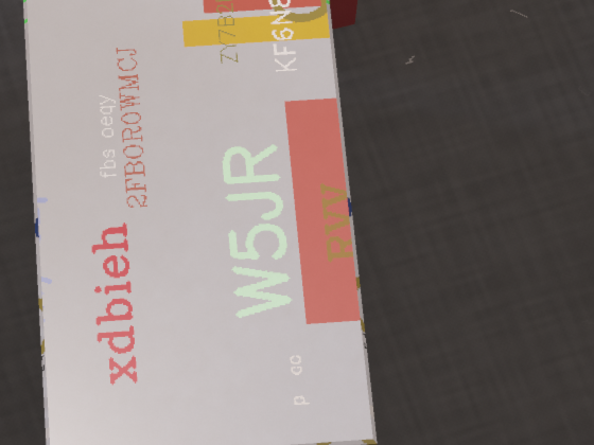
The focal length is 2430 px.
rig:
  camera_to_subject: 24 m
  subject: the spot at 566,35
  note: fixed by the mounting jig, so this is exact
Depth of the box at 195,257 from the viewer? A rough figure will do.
roughly 20 inches
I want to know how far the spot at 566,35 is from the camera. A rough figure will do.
It looks closer to 24 inches, so I'd double-check that 24 m.
